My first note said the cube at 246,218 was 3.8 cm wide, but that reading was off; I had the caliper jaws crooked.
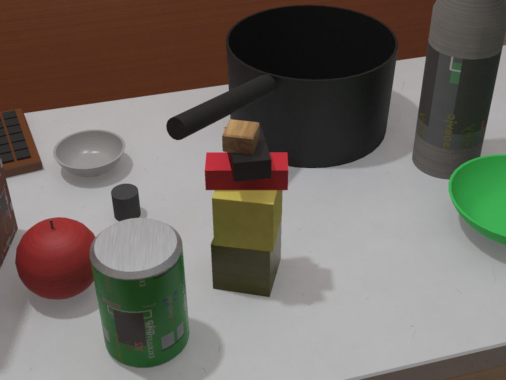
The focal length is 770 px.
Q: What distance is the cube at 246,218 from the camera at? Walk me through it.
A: Actual span ~ 6.3 cm
Edges: (213, 220), (280, 220)
Span in pixels = 280 - 213 = 67 px
Depth = focal length * actual span / span in pixels = 770 * 6.3 / 67 = 72.4 cm
